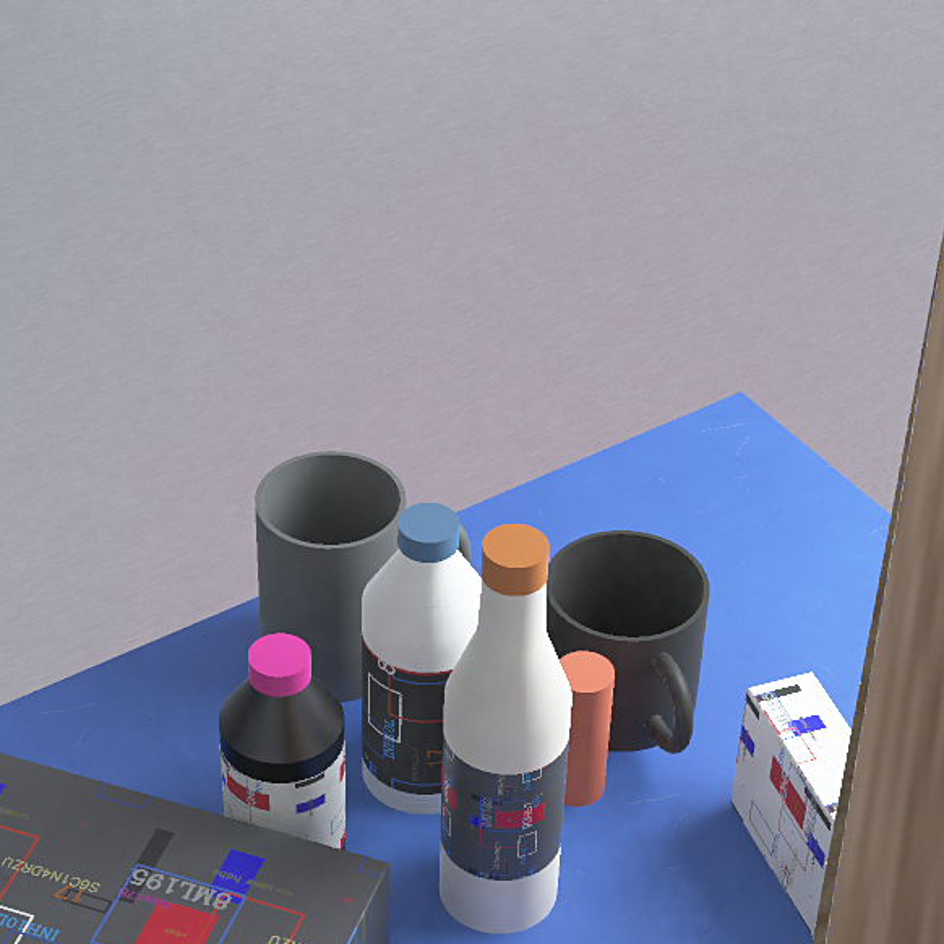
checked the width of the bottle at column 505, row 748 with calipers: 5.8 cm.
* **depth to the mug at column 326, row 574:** 130 cm
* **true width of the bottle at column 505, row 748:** 5.8 cm
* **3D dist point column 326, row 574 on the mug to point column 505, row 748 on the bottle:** 18.7 cm
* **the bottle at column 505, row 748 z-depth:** 115.8 cm
